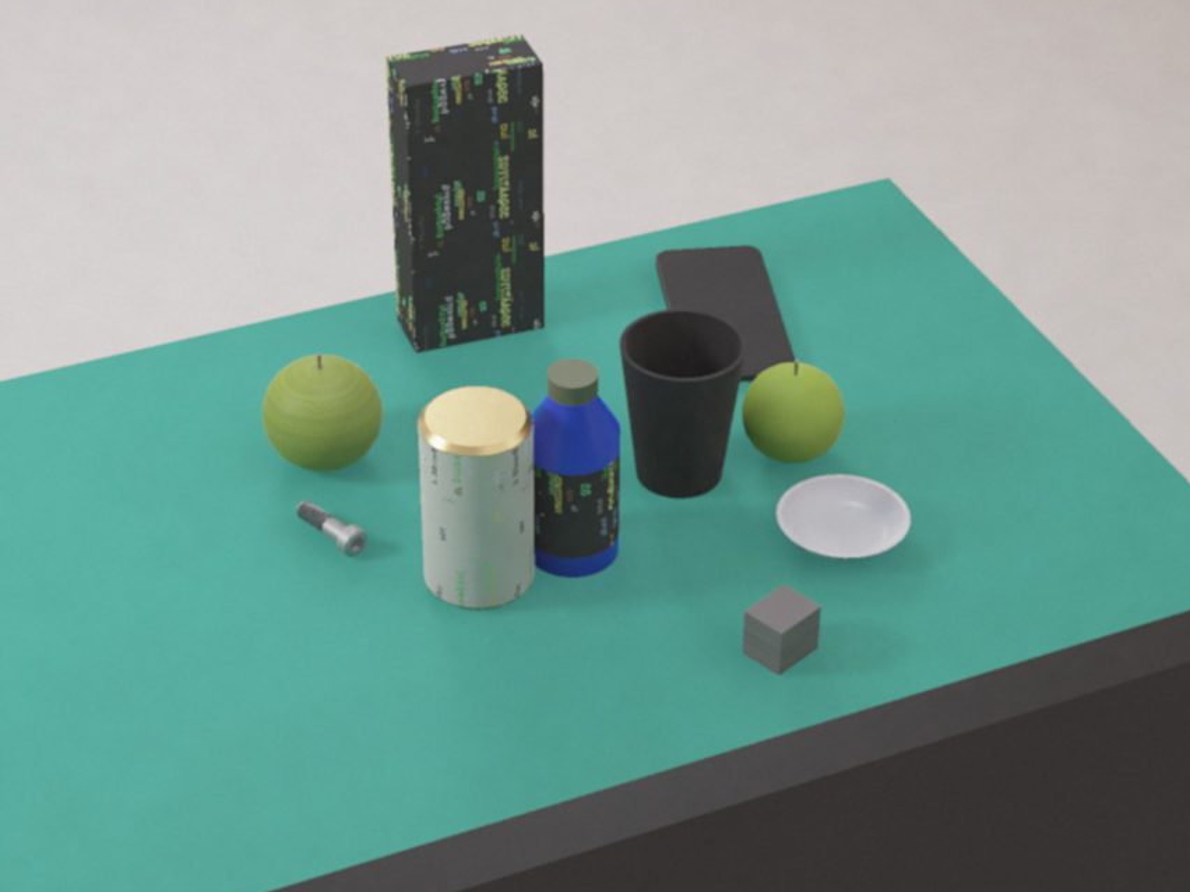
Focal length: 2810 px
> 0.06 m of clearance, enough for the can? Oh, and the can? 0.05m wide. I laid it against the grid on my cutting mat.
Yes.
